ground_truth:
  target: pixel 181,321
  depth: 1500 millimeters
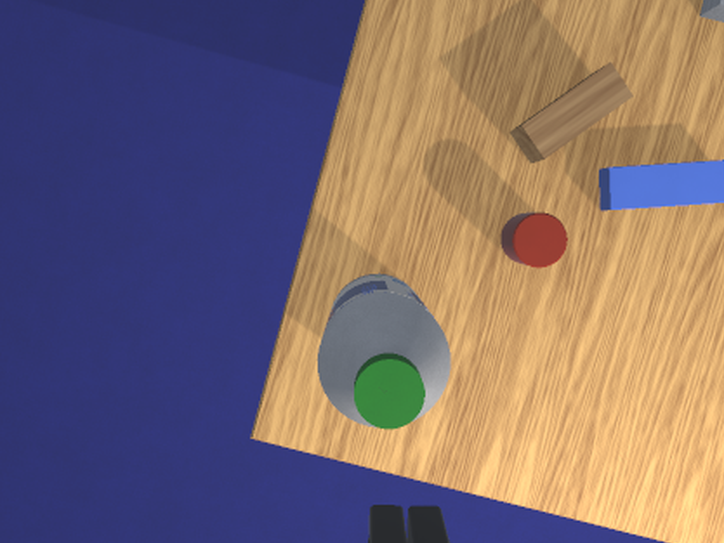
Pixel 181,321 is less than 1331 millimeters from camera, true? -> no
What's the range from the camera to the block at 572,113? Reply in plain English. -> It's 508 millimeters away.
